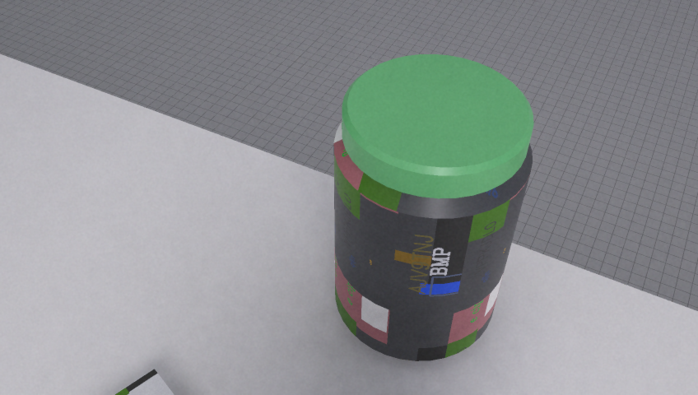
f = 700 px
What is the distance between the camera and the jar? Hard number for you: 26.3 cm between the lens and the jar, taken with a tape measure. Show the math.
Distance from the camera = 26.3 cm, as given
No estimate is needed, so the answer is 26.3 cm.
